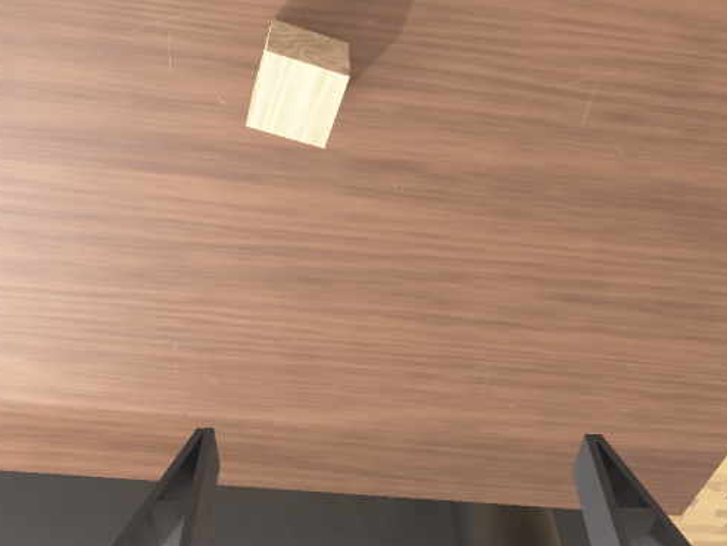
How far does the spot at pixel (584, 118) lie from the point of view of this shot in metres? 0.359
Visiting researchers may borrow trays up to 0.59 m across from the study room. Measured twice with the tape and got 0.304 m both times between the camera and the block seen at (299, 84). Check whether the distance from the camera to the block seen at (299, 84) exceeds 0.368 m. No.
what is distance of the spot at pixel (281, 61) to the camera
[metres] 0.297
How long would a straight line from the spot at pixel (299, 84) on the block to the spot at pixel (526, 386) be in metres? 0.277
